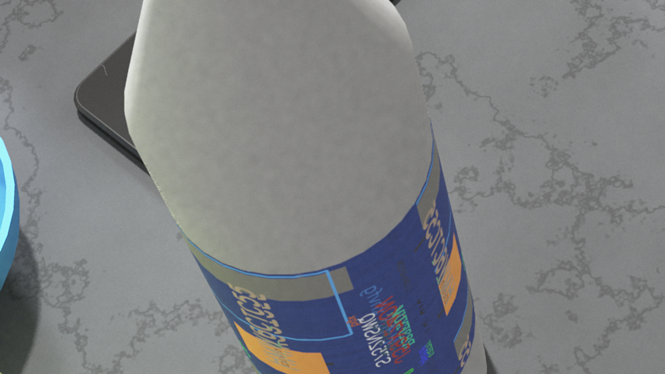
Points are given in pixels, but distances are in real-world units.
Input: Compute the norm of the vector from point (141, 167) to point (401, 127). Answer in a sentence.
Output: It comes to 250 mm.
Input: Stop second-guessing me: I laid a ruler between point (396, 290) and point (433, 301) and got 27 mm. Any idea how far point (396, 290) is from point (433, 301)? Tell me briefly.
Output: 27 mm
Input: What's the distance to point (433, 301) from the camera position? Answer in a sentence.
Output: It's 477 mm away.
